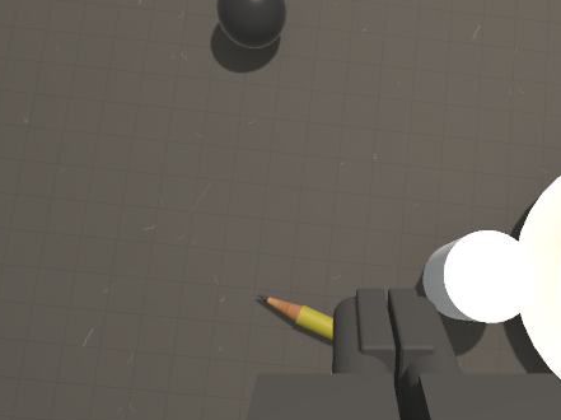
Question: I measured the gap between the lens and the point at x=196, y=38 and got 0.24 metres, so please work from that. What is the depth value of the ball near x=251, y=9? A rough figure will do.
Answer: It's 0.21 metres away.

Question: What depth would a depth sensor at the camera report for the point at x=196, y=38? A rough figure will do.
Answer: That's 0.24 metres.

